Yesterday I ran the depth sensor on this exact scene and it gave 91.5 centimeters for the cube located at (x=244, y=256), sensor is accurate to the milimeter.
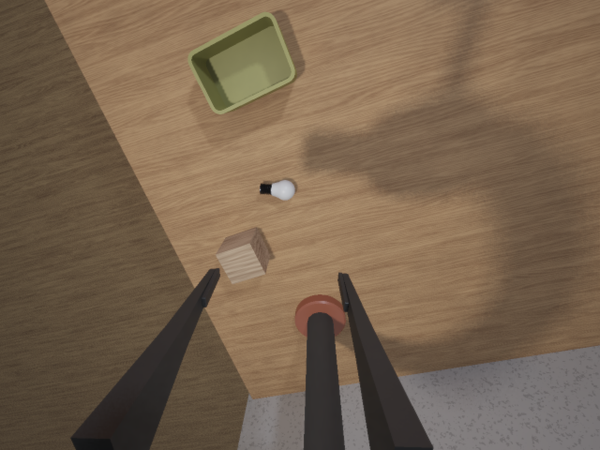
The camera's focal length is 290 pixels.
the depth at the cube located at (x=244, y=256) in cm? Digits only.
91.5
